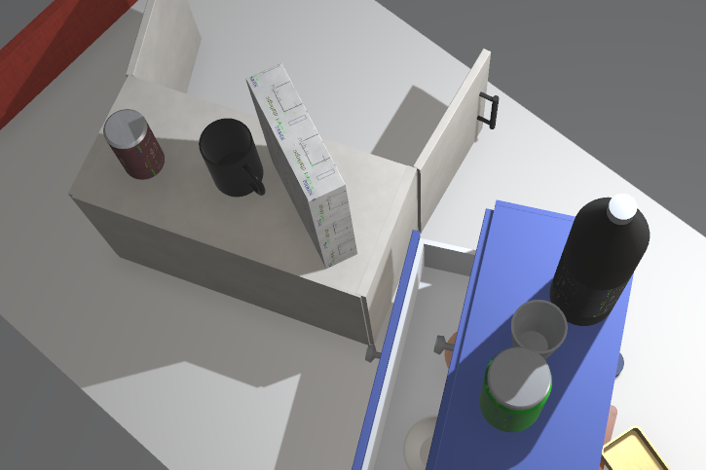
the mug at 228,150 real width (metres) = 0.076
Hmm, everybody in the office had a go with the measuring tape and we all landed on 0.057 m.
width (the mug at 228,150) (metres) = 0.057
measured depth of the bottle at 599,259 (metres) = 0.887
